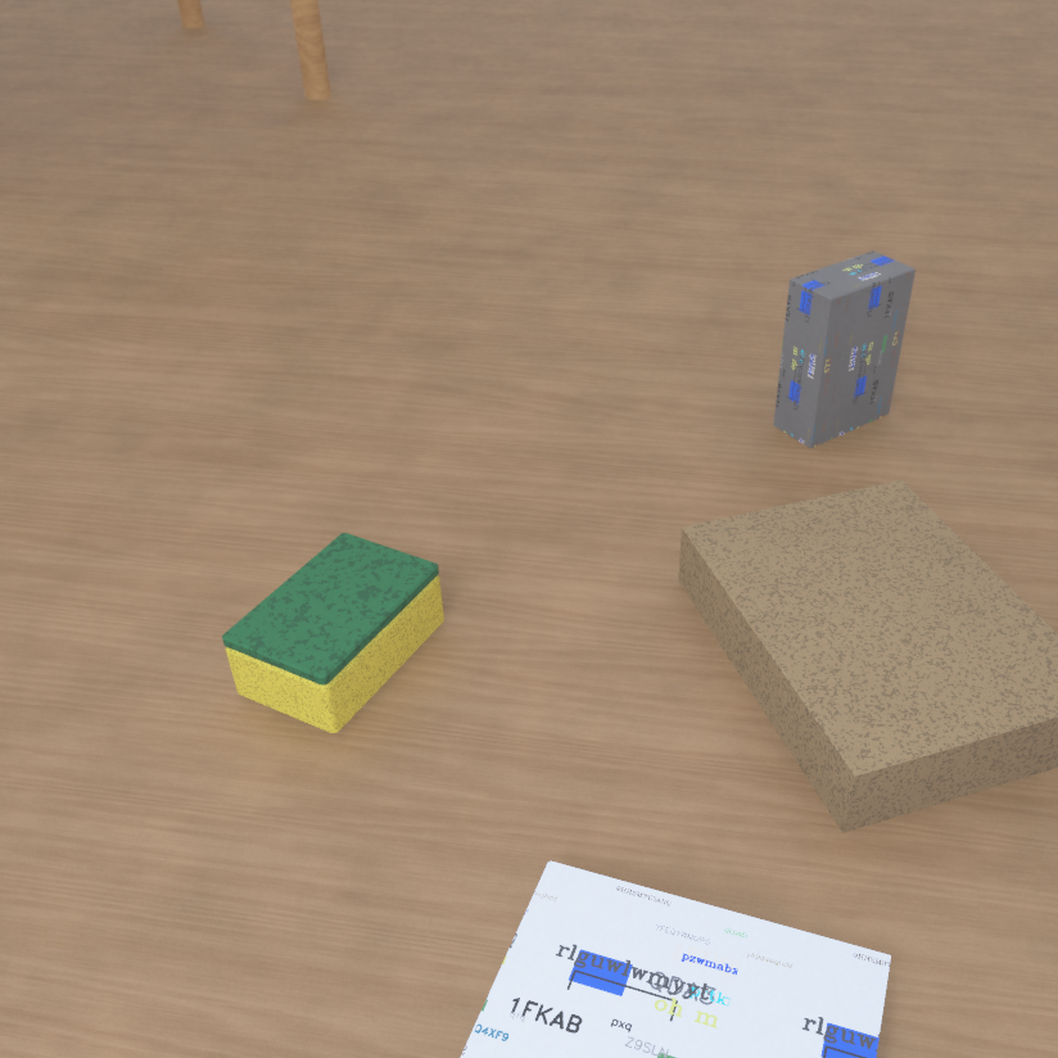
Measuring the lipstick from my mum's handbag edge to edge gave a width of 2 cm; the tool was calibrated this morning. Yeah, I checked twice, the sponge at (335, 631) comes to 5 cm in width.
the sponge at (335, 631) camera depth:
38 cm
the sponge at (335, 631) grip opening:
5 cm
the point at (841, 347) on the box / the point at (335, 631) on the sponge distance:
26 cm
